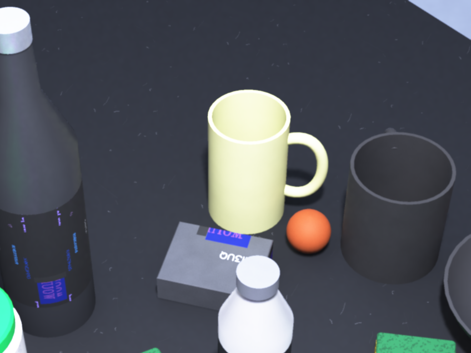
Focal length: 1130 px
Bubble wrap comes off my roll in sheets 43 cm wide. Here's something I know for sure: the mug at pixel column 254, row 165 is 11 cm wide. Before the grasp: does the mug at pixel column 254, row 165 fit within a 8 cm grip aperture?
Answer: no
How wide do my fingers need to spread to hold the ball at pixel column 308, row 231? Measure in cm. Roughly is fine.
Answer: 4 cm
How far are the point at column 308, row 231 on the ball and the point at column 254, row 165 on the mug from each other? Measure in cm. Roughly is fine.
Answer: 8 cm
